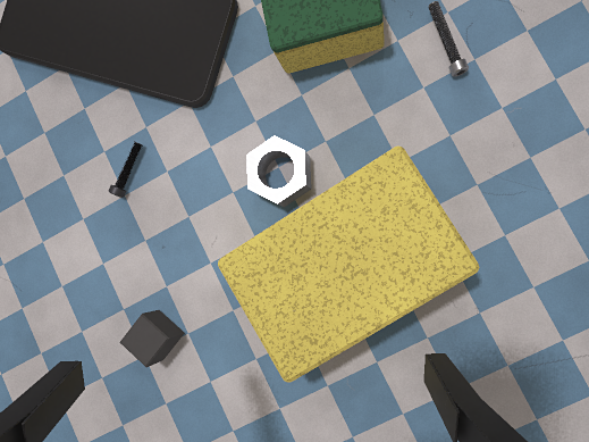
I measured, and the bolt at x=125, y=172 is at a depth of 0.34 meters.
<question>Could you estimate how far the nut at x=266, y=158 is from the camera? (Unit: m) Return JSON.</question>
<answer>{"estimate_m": 0.314}</answer>
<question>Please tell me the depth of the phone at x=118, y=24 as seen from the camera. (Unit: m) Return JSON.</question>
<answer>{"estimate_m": 0.348}</answer>
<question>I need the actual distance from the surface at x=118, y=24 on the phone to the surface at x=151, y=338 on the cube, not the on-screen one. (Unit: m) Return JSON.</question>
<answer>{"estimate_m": 0.22}</answer>
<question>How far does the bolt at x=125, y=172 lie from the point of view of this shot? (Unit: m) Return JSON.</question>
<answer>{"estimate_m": 0.34}</answer>
